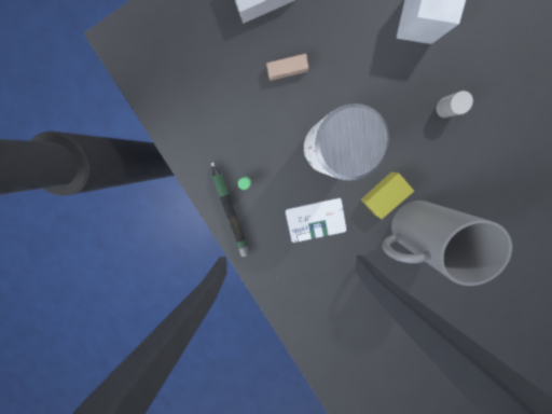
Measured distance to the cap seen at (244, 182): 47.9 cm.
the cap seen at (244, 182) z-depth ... 47.9 cm
